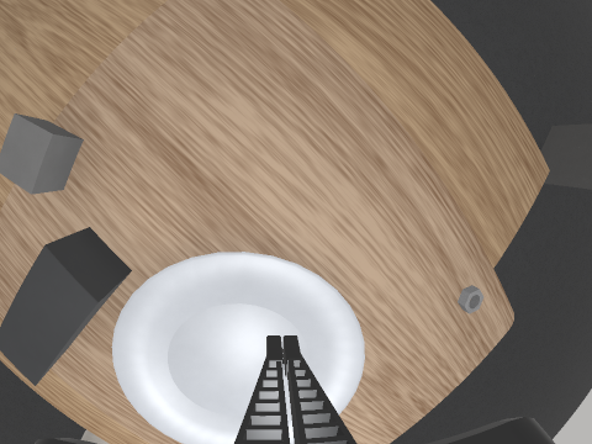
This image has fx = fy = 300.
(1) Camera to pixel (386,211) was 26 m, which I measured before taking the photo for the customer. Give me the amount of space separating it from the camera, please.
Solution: 26 m can't be right. It looks like about 26 centimeters.
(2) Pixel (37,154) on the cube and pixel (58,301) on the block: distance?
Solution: around 10.8 centimeters
